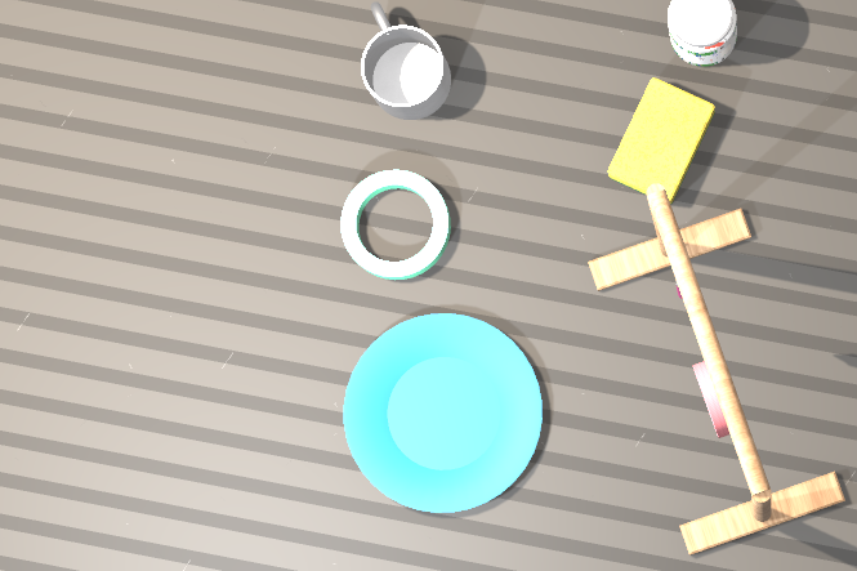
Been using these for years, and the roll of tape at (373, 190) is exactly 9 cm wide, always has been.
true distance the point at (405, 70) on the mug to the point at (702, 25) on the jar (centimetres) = 26
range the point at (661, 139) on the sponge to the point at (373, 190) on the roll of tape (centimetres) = 24
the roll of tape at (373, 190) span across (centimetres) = 9
